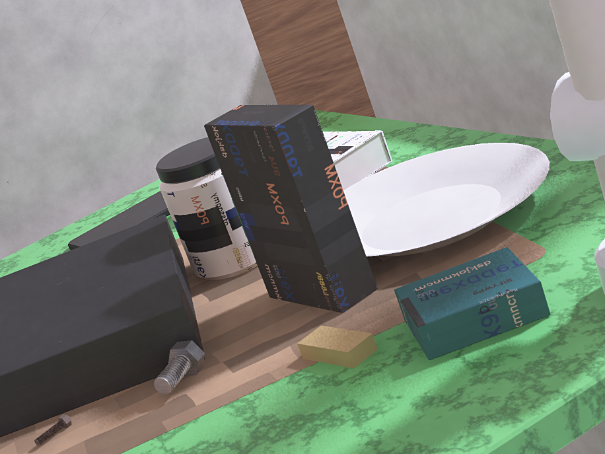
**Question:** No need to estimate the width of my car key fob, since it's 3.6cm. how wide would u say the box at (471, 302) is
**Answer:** 9.5cm

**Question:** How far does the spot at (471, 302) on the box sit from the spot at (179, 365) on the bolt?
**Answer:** 23.7cm

